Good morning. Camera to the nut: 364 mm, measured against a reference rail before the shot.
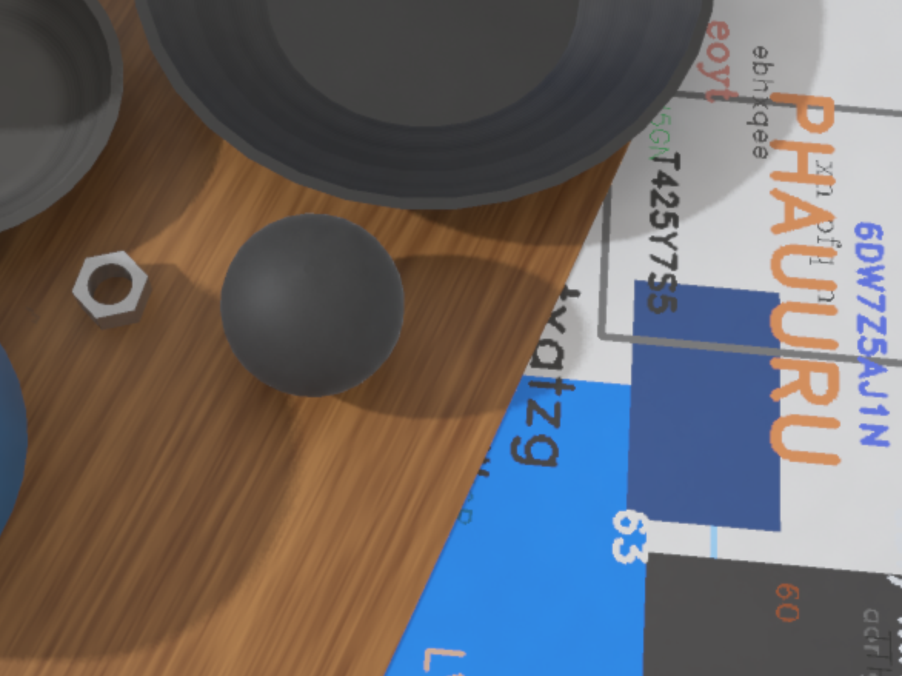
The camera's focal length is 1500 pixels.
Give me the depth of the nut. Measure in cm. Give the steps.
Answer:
Depth = 36.4 cm (as stated)
Answer: 36.4 cm
